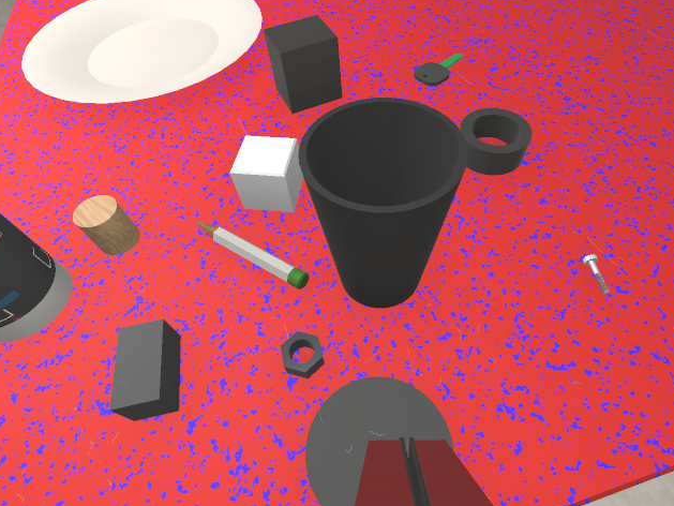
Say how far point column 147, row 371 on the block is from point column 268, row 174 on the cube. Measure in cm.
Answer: 12.2 centimeters
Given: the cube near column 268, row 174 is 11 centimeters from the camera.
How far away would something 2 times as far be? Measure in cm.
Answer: 22 centimeters
